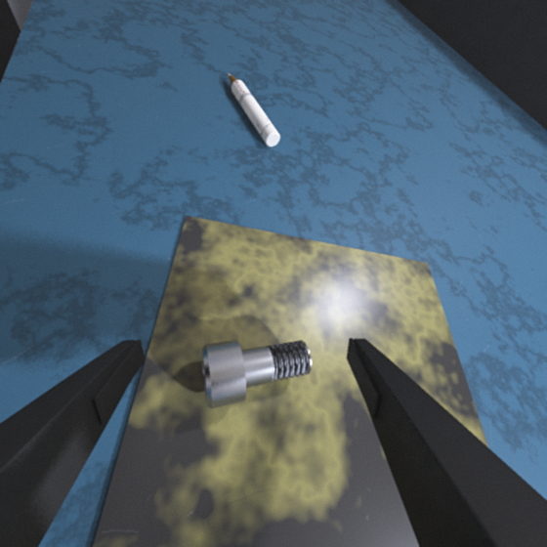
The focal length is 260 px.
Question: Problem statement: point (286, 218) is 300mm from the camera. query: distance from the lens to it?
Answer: 300mm

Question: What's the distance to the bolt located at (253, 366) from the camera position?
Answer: 172mm

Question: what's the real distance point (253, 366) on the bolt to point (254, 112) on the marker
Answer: 346mm

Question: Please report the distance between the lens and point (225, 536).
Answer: 152mm

